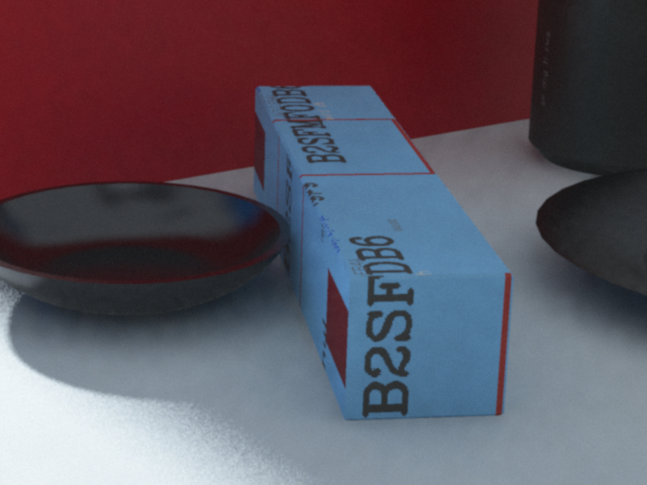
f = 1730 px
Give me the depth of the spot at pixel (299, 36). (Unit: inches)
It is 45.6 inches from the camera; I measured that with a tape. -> 45.6 inches
